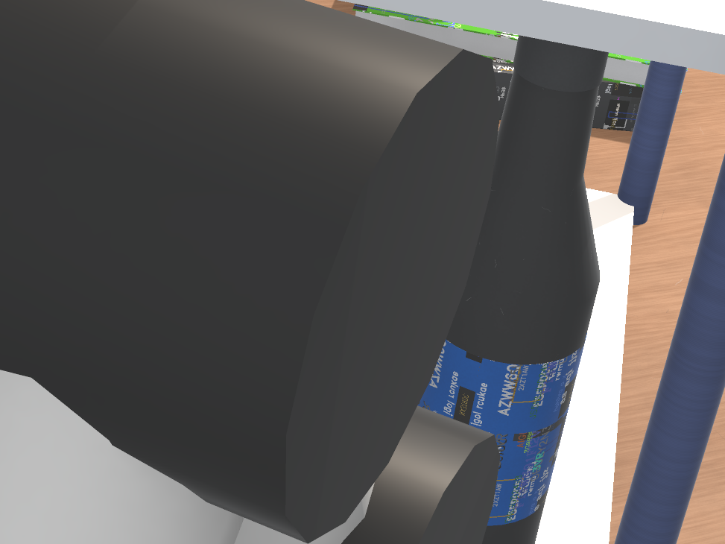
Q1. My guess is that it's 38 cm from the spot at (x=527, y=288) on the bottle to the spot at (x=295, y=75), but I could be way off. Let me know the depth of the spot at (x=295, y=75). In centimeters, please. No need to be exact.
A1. Around 26 cm.

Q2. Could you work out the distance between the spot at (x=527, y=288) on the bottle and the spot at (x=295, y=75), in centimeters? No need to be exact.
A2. Around 31 cm.

